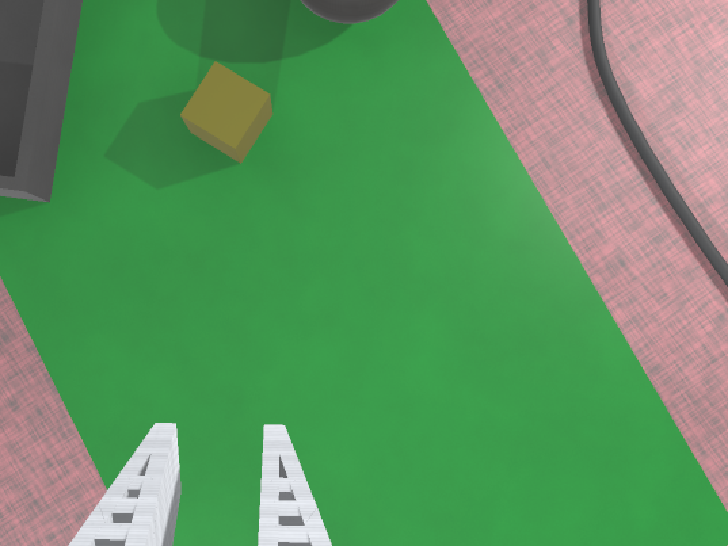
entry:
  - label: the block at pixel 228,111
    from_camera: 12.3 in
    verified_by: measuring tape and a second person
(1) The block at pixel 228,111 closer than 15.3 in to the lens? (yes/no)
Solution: yes
